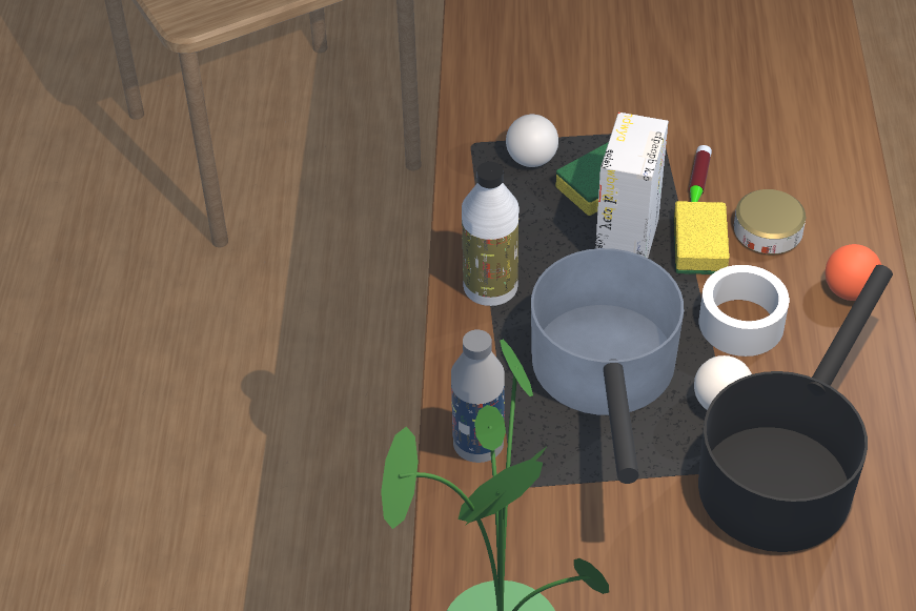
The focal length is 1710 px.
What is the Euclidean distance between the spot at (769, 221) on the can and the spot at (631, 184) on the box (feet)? Approximately 0.7 ft
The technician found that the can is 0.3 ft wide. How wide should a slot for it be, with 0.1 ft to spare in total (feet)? 0.4 ft
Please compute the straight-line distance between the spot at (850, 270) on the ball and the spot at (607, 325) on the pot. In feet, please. Approximately 1 ft
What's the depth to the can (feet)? Approximately 7.5 ft
